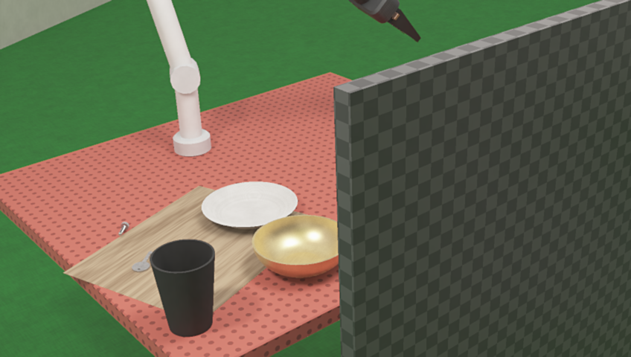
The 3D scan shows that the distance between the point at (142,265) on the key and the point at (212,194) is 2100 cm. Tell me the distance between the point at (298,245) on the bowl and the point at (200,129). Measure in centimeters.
Around 45.1 cm
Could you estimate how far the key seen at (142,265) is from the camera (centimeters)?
Around 135.2 cm
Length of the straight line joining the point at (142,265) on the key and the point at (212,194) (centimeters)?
About 21.9 cm, going by the photo. Is 2100 cm a typo?
